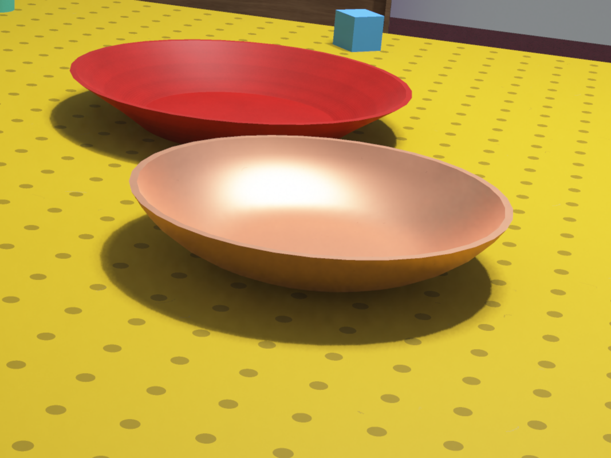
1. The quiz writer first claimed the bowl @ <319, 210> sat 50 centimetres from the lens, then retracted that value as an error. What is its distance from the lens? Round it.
57 centimetres
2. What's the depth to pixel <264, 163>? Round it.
58 centimetres
